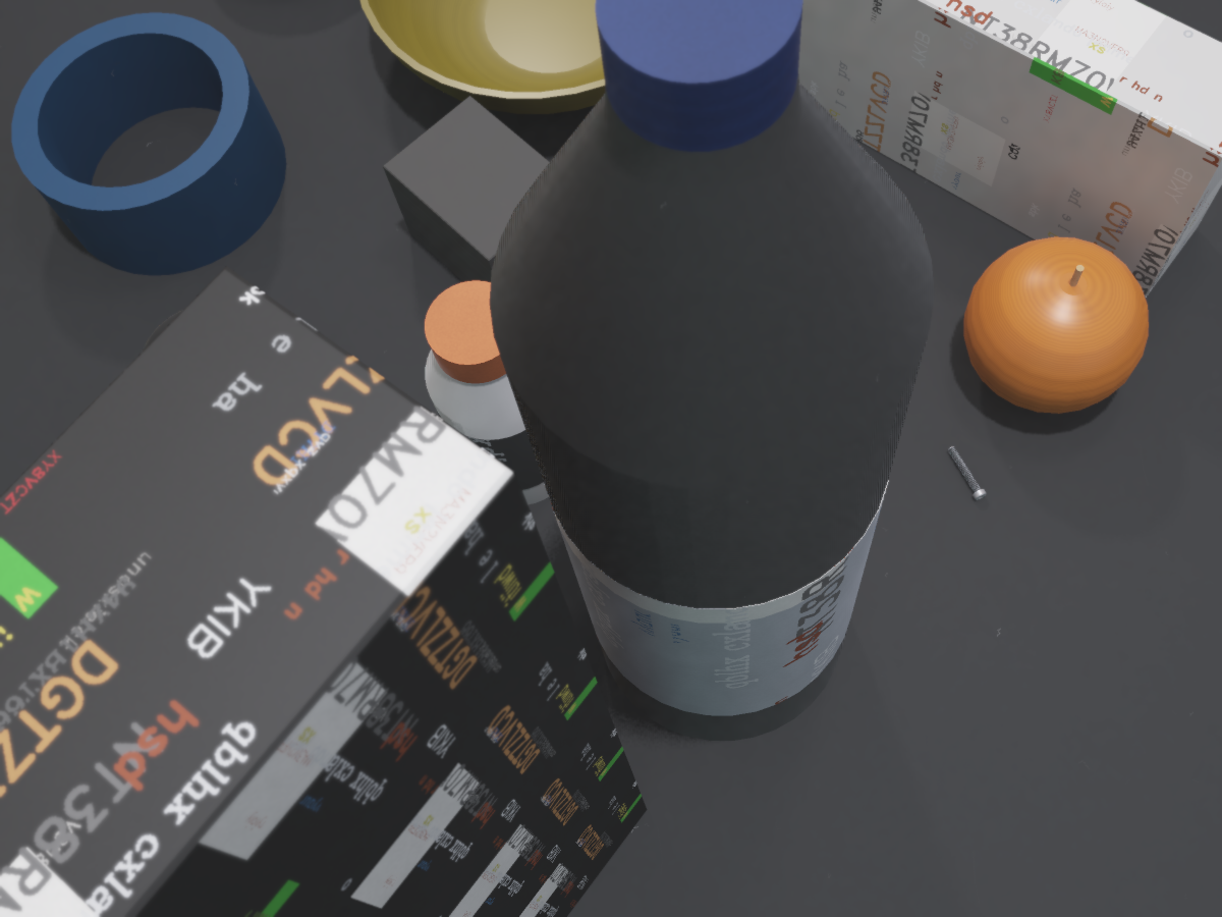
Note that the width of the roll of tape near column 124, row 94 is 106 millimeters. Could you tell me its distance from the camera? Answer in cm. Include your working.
Physical span = 10.6 cm (from the question)
Edge pixels: (62, 218), (246, 67)
Span in pixels = √((246 - 62)² + (218 - 67)²) = 238 px
Focal length ≈ 1330 px
Distance from the camera = focal length × physical span / span in pixels = 1330 × 10.6 / 238 = 59.2 cm
